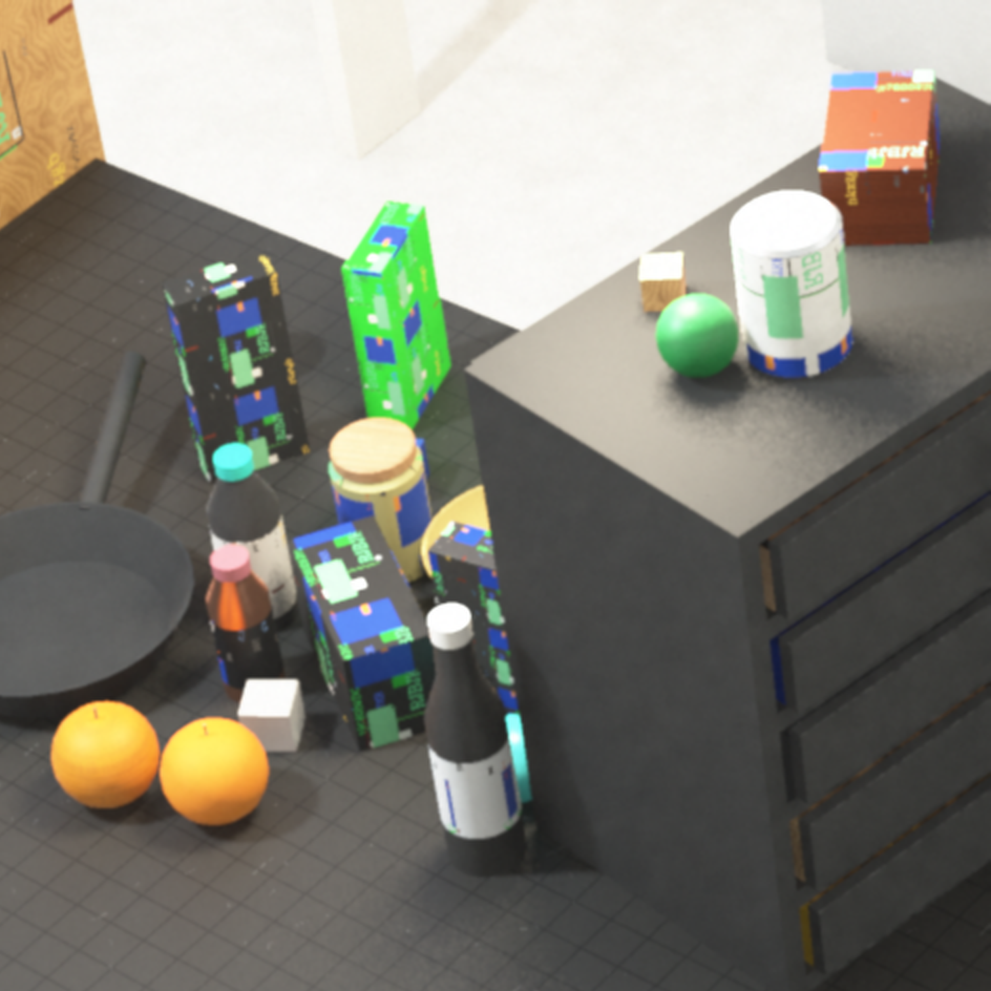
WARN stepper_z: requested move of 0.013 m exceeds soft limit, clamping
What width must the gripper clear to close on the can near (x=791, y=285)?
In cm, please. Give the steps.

Depth ≈ 315.0 cm
Opposite edges: (737, 291), (846, 279)
Apparent span = √((846 - 737)² + (291 - 279)²) = 110 px
Focal length ≈ 4670 px
Actual span = depth × apparent span / focal length = 315.0 × 110 / 4670 = 7.4 cm
